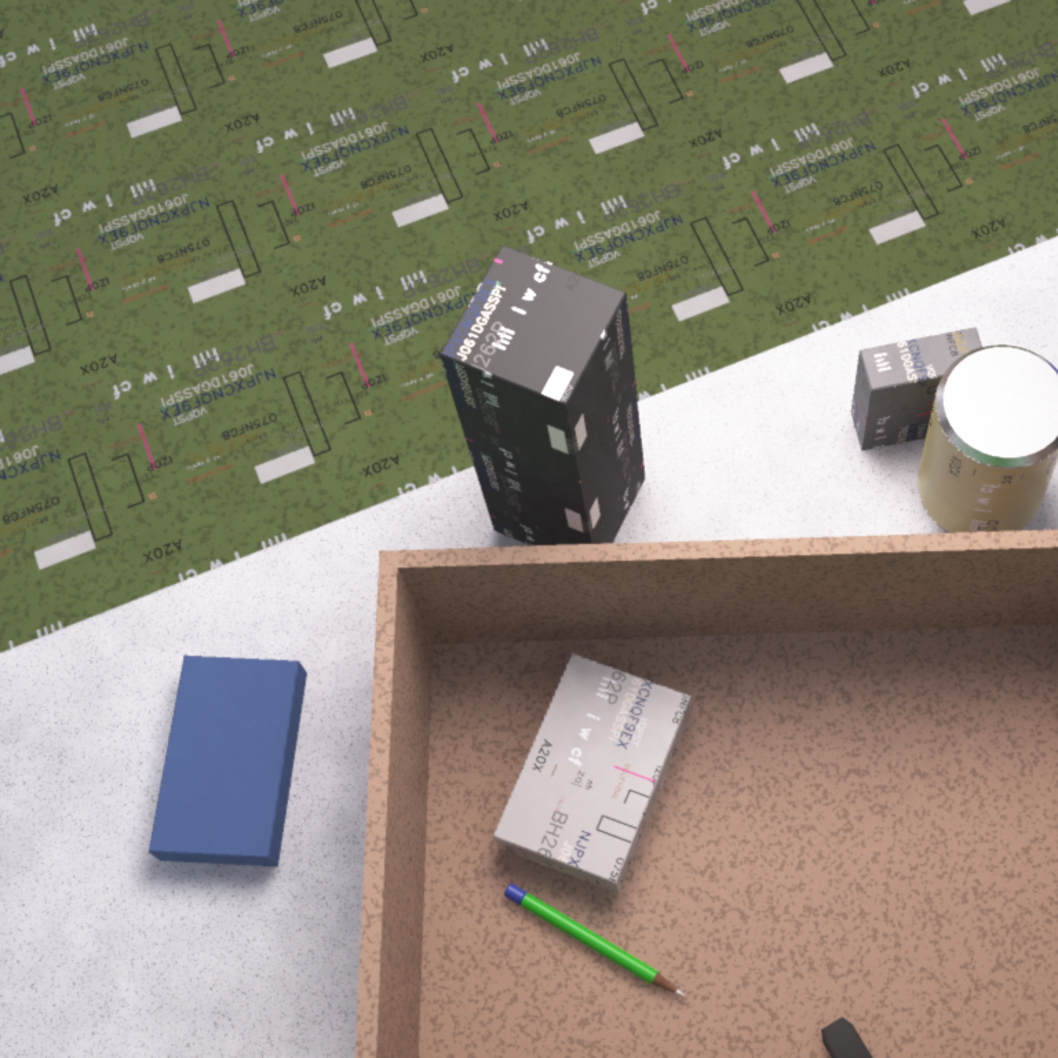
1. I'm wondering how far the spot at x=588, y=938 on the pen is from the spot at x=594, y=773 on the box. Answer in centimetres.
8.7 cm.
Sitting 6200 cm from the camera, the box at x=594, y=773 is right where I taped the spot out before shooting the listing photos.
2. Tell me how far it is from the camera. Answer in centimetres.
It looks closer to 94.9 cm, so I'd double-check that 6200 cm.
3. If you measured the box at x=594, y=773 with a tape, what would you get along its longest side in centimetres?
11.3 cm.
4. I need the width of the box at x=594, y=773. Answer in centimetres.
7.3 cm.
